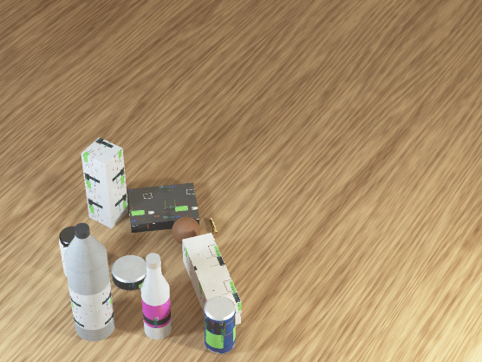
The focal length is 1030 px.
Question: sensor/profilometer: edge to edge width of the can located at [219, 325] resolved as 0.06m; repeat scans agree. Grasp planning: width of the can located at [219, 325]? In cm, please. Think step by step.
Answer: Actual size ≈ 6.0 cm (given)
No estimate is needed, so the answer is 6.0 cm.
